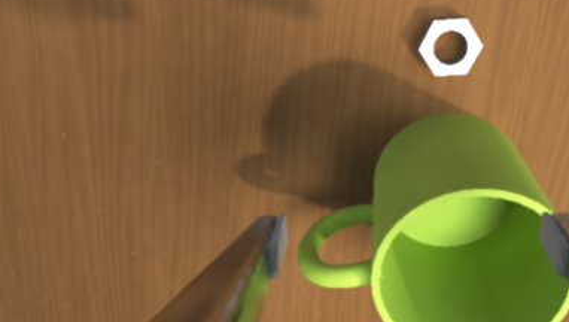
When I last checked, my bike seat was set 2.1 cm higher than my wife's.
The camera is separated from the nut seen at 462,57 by 24.5 cm.
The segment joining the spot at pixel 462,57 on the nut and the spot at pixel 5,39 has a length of 22.8 cm.
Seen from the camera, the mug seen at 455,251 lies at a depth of 28.7 cm.
